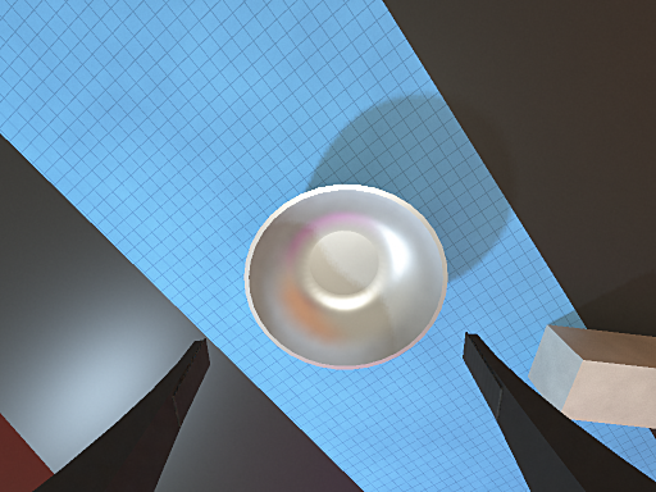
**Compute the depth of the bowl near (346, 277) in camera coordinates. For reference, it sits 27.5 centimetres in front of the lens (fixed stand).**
The distance between the lens and the bowl near (346, 277) is 27.5 centimetres.

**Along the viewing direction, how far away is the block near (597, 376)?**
The range from the camera to the block near (597, 376) is 25.2 centimetres.

